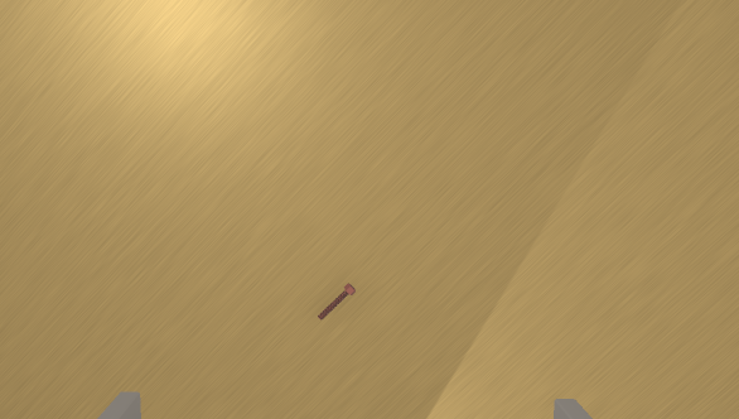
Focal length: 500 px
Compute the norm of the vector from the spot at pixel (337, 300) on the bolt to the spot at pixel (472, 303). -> 6.4 centimetres
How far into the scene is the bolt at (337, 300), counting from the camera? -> 23.6 centimetres
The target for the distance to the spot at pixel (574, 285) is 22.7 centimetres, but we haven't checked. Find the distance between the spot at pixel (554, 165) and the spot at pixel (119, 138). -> 20.1 centimetres
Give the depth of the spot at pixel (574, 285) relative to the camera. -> 24.6 centimetres
